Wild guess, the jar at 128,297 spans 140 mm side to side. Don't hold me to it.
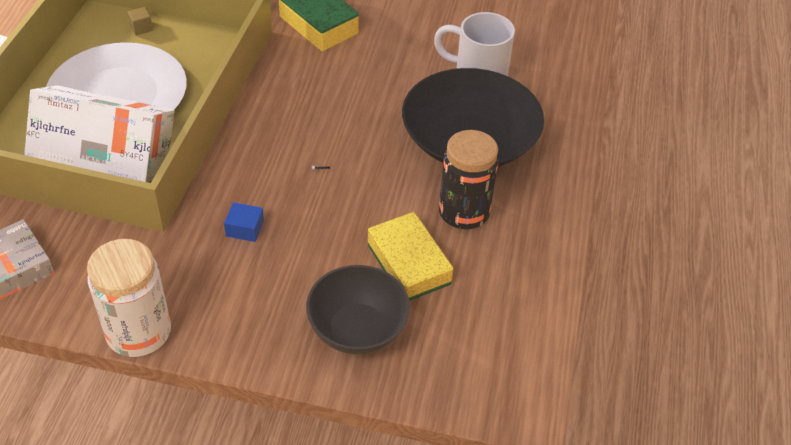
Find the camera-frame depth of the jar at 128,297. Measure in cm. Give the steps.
Physical span ≈ 7.0 cm
Edges: (95, 308), (162, 287)
Span in the image = √((162 - 95)² + (308 - 287)²) = 70 px
Focal length ≈ 1000 px
Depth = focal length × physical span / span in the image = 1000 × 7.0 / 70 = 100.0 cm
